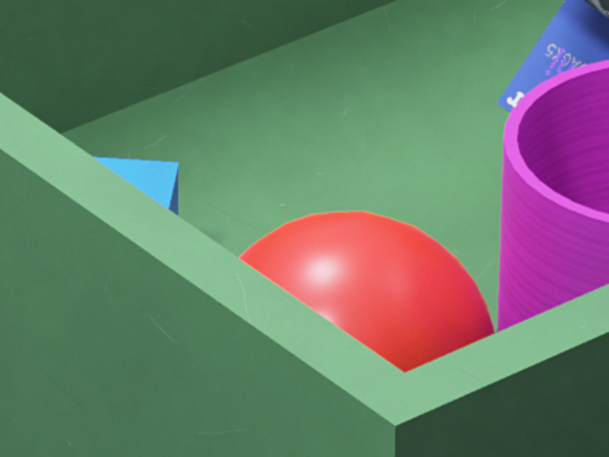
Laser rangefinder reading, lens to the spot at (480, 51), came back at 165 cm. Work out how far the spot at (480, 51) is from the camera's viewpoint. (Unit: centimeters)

165 cm

